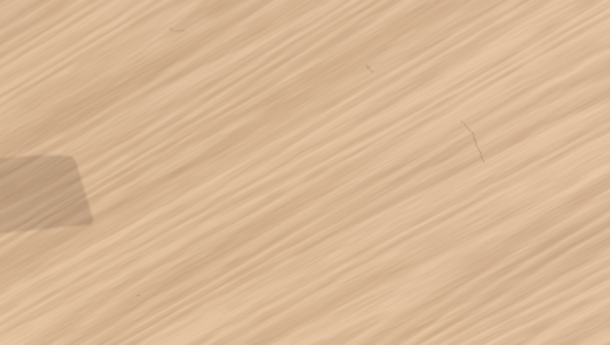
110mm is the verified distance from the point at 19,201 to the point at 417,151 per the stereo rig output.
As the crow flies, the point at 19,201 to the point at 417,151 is 110mm.
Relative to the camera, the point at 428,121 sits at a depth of 205mm.
